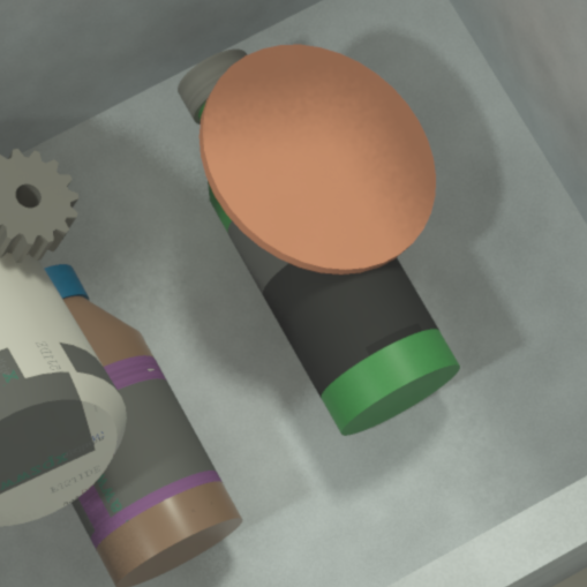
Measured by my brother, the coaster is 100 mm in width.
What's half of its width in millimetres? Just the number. 50
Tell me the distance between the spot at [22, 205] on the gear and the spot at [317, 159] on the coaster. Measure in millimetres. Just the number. 122
